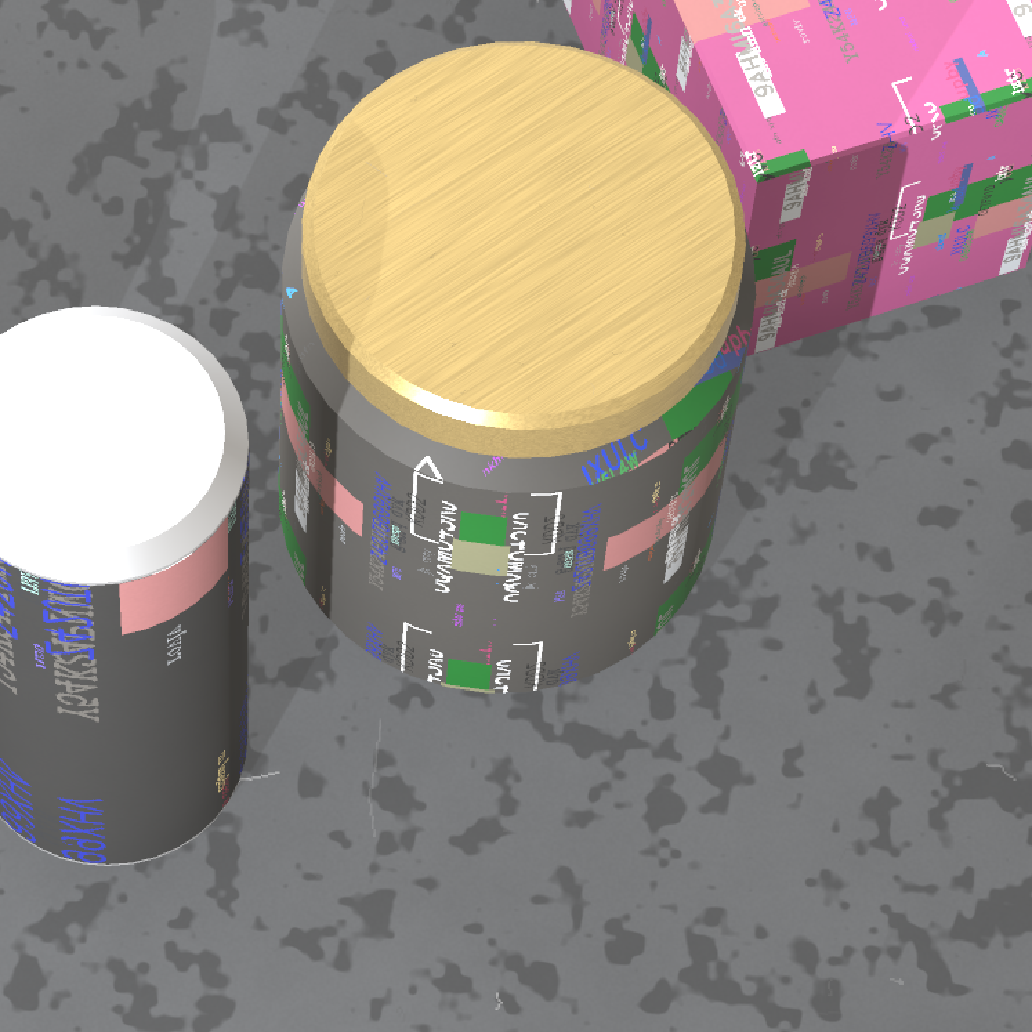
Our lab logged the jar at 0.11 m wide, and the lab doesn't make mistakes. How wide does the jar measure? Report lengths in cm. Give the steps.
Real size ≈ 11.0 cm, as given
There's nothing to calculate: the width is 11.0 cm.
